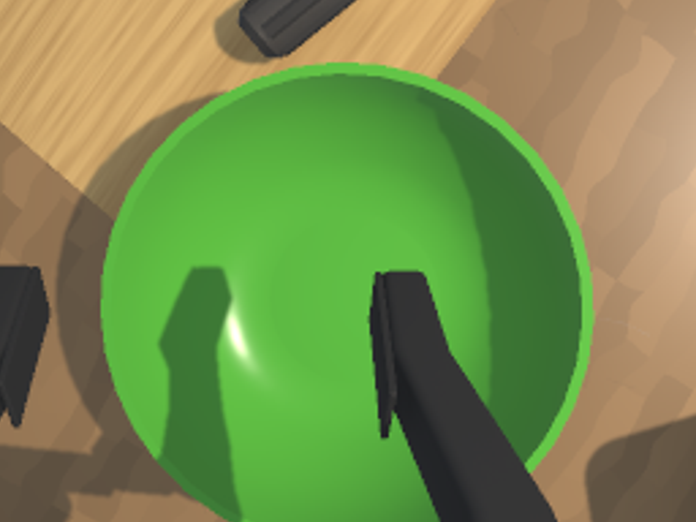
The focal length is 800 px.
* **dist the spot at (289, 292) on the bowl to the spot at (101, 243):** 65 millimeters
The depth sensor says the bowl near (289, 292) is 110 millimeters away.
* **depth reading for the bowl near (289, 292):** 110 millimeters
